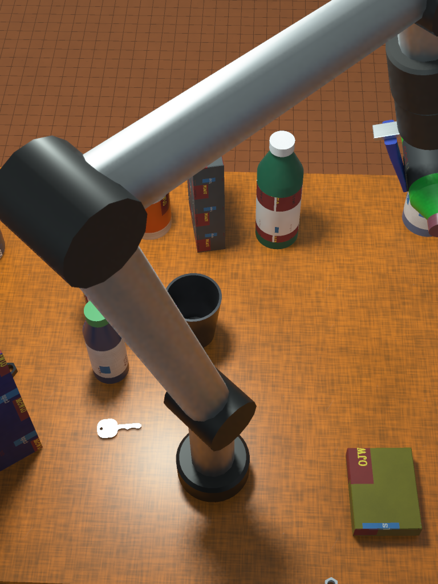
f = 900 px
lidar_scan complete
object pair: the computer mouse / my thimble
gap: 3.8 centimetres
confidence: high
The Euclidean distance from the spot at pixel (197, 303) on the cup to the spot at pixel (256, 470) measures 22 centimetres.
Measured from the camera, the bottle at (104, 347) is 100.9 centimetres away.
